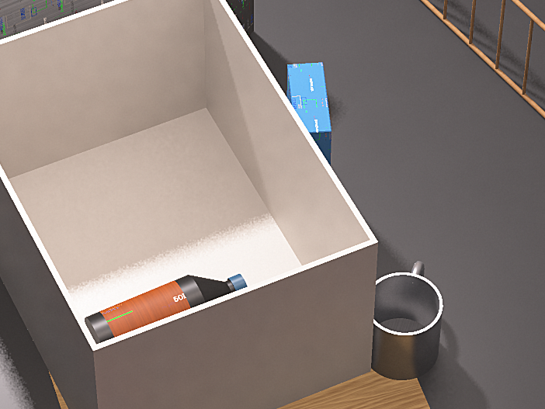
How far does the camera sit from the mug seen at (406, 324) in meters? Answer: I'd estimate 2.81 m.
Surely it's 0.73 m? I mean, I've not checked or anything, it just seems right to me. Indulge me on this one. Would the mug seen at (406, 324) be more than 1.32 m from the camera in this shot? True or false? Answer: True.
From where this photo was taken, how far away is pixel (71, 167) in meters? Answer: 2.94 m, roughly.
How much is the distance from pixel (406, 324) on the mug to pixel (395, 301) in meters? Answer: Around 0.03 m.
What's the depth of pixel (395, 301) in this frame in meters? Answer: Depth: 2.8 m.
